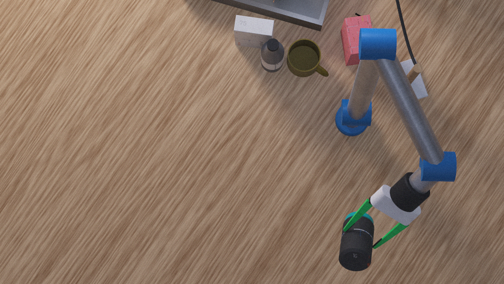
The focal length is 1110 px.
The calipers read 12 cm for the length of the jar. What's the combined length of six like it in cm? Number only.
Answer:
72
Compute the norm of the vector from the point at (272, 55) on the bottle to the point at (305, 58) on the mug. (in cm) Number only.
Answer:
18
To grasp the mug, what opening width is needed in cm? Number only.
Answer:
8
